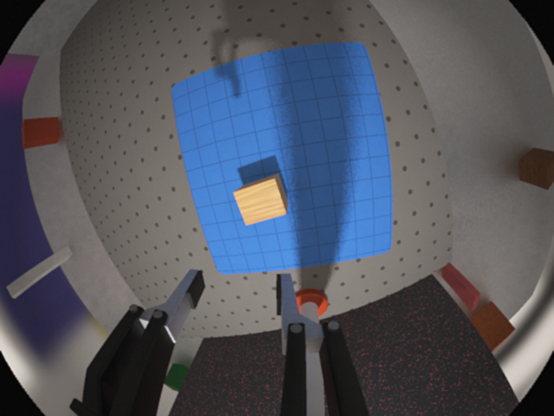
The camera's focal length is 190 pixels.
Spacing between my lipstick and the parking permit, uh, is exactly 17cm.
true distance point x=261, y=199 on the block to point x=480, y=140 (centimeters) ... 168.5
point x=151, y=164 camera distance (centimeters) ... 35.9
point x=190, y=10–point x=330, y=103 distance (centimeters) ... 39.4
